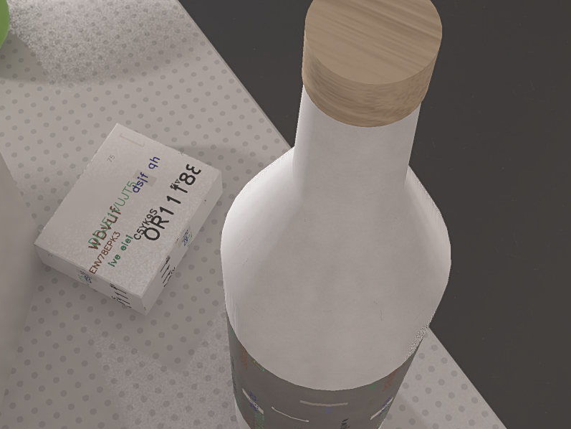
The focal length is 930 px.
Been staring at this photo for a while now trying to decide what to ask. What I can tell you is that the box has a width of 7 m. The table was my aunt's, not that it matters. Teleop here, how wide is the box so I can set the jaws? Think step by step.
7 m can't be right, so I'll go by the picture.
Depth ≈ 50.2 cm
Opposite edges: (76, 182), (186, 250)
Apparent size = √((186 - 76)² + (250 - 182)²) = 129 px
True size = depth · apparent size / focal length = 50.2 · 129 / 930 = 7.0 cm
